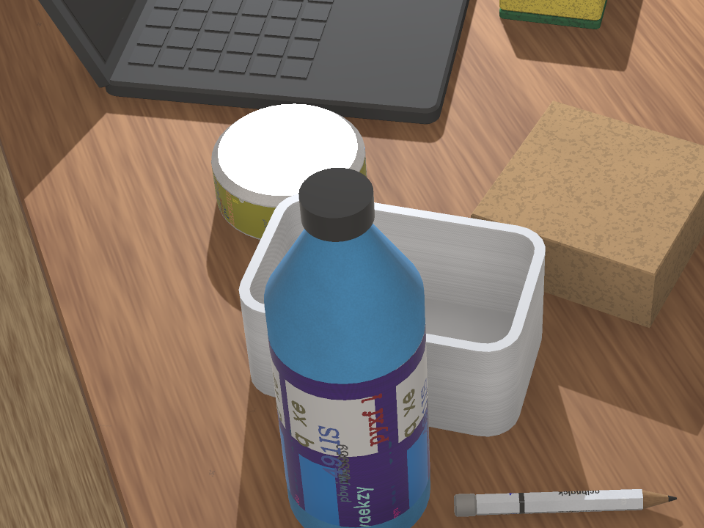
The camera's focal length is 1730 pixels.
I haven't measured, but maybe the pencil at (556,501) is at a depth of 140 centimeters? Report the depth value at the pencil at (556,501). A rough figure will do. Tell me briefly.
80 centimeters.
